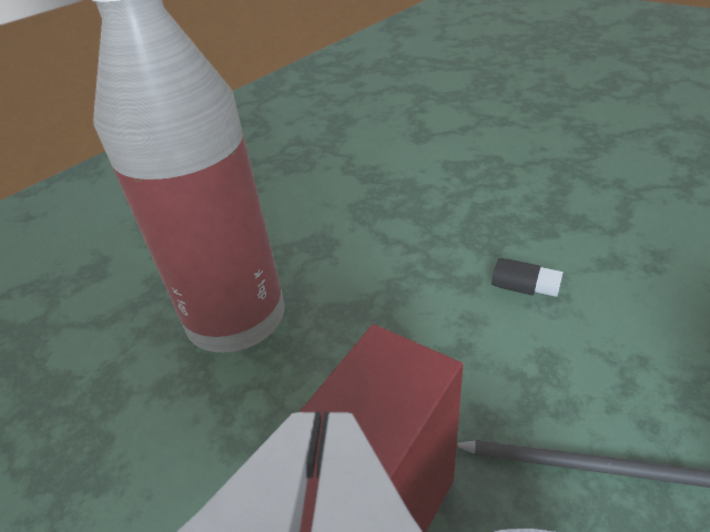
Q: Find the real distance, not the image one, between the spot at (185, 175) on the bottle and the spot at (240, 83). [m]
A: I get 2.51 m.
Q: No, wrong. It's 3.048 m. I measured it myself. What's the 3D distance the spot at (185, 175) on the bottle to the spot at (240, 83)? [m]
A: Straight line: 3.048 m.
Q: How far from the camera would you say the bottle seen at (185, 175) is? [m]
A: It's 0.297 m away.
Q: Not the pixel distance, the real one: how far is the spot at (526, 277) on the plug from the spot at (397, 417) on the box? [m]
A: It comes to 0.227 m.
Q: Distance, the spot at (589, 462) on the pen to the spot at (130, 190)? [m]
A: It comes to 0.308 m.
